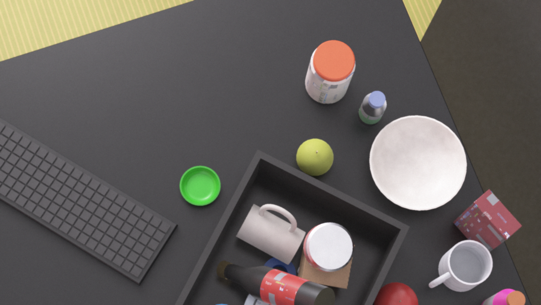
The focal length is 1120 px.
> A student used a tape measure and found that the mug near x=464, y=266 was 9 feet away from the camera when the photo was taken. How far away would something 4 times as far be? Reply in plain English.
That comes to 36 feet.
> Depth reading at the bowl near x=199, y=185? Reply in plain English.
9 feet from the camera.
